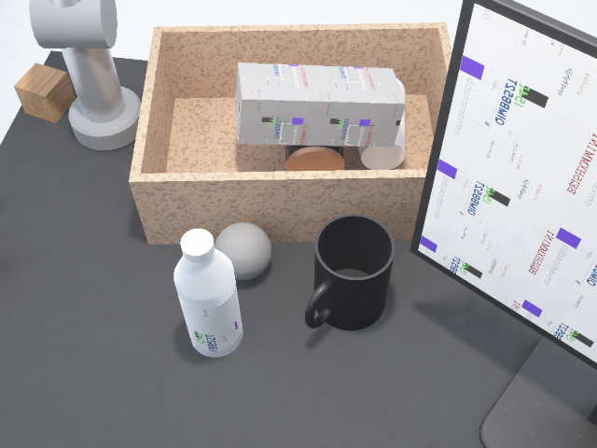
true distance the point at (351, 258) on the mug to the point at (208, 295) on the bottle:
21 cm
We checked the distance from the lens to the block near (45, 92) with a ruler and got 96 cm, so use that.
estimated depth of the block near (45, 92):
96 cm
